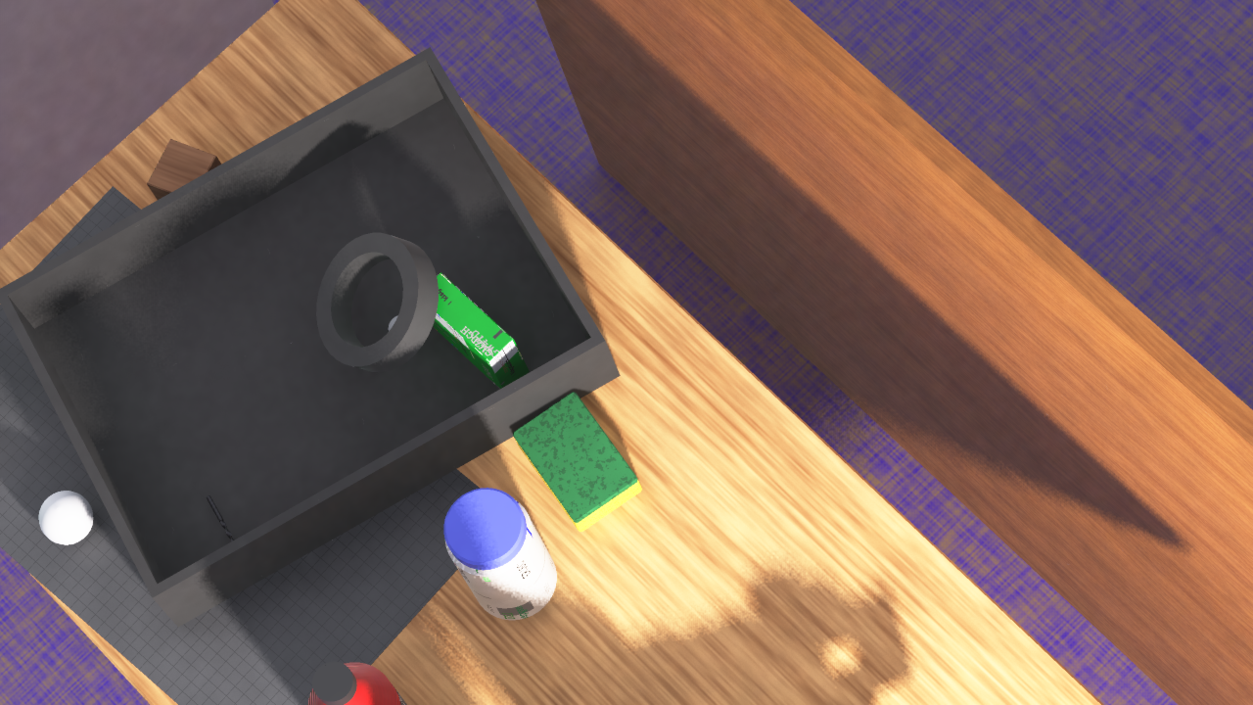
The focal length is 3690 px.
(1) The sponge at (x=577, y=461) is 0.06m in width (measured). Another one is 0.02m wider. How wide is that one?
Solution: 0.08m.
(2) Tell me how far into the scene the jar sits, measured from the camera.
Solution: 2.7m.
